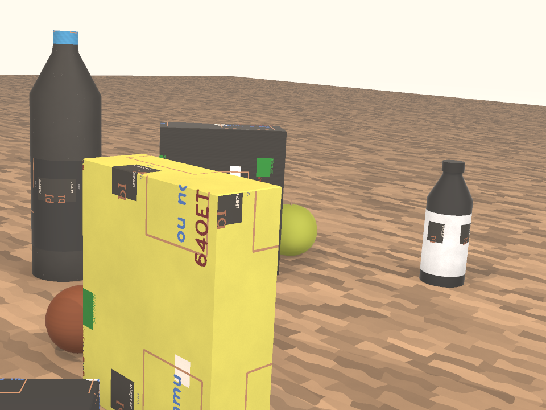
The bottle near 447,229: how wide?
about 59 mm
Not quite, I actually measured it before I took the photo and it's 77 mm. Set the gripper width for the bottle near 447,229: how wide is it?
77 mm
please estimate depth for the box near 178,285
about 703 mm
